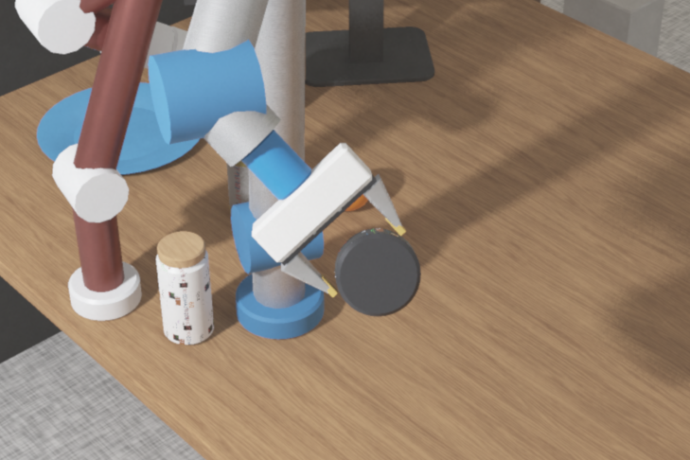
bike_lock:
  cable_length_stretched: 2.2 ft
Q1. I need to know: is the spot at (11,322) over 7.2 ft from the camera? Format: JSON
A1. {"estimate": true}

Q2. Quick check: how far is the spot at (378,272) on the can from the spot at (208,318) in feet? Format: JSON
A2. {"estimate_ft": 1.5}

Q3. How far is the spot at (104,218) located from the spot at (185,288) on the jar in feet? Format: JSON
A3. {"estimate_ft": 0.4}

